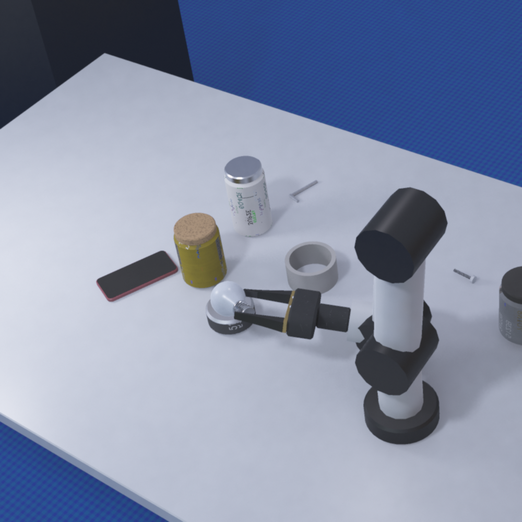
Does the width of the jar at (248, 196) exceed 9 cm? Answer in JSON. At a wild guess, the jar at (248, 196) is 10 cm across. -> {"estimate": false}
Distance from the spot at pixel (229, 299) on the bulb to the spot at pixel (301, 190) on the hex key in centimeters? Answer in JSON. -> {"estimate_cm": 47}
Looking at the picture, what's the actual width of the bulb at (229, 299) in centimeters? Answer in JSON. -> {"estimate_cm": 6}
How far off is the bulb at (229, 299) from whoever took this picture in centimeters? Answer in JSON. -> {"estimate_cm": 183}
